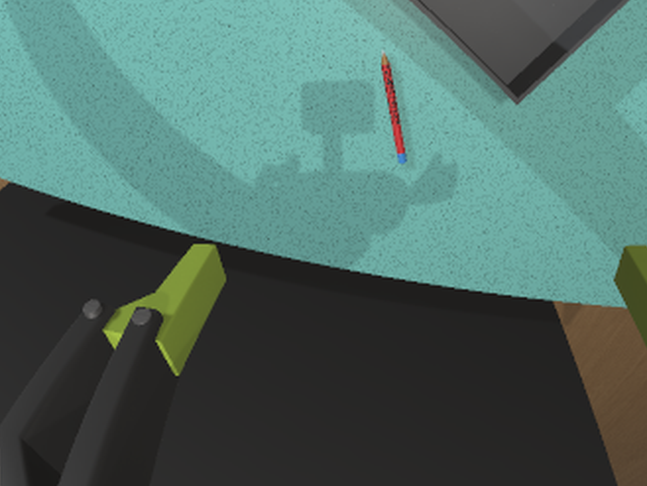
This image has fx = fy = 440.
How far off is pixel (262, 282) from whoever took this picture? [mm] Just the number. 690
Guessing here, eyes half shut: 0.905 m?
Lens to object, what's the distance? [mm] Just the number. 690
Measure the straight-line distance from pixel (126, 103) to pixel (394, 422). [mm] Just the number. 467
